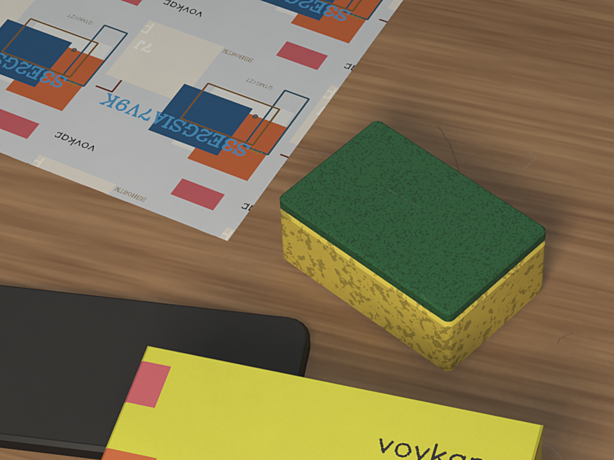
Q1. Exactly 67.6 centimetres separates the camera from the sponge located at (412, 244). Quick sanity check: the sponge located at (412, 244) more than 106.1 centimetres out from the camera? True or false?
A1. False.

